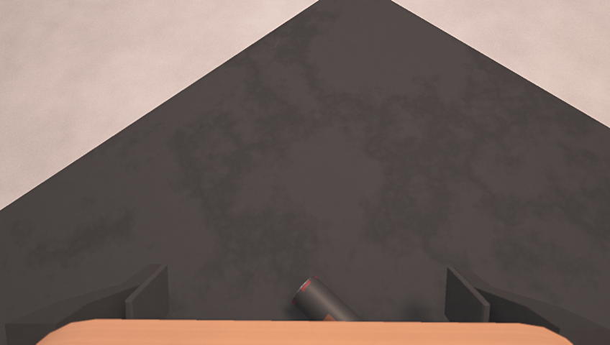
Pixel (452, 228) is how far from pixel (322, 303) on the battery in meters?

Around 0.07 m

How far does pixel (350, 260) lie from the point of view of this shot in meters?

Around 0.16 m

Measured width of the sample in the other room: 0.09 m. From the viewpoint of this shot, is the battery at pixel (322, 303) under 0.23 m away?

Yep

